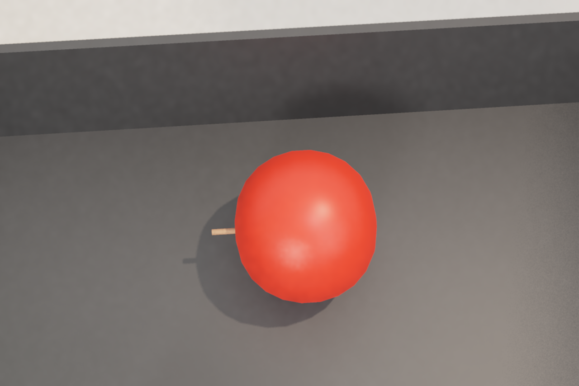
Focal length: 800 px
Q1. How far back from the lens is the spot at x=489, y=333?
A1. 35.9 centimeters

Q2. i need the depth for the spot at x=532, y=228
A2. 37.9 centimeters

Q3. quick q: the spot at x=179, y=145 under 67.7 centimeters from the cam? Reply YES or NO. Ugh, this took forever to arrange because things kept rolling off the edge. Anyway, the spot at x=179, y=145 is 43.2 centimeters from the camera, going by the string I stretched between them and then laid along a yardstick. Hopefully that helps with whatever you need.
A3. YES

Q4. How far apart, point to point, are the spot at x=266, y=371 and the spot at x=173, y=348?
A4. 4.7 centimeters

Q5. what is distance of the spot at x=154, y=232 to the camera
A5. 41.2 centimeters

